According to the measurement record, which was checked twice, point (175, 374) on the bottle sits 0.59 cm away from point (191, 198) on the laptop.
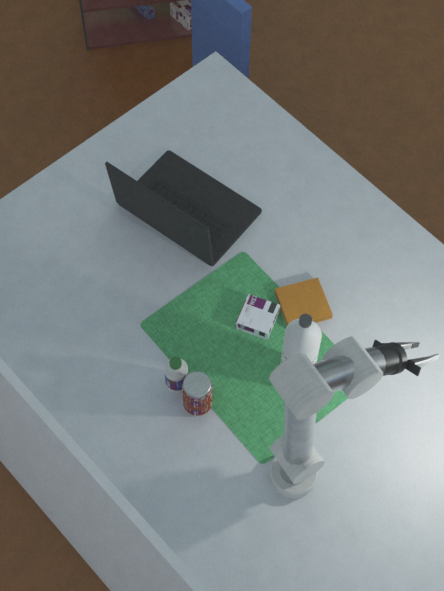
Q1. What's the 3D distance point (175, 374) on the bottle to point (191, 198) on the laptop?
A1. 0.59 cm can't be right. It looks like about 0.59 meters.

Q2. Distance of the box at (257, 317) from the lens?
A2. The camera is 2.74 meters from the box at (257, 317).

